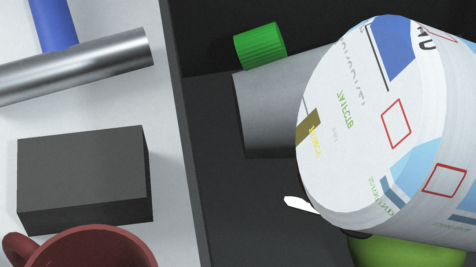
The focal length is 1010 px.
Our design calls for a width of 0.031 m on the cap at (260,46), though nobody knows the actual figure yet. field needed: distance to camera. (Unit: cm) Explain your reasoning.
True size ≈ 2.8 cm
Edges: (237, 54), (282, 38)
Size in the image = √((282 − 237)² + (54 − 38)²) = 48 px
Depth = focal length × true size ÷ size in the image = 1010 × 2.8 ÷ 48 = 58.9 cm
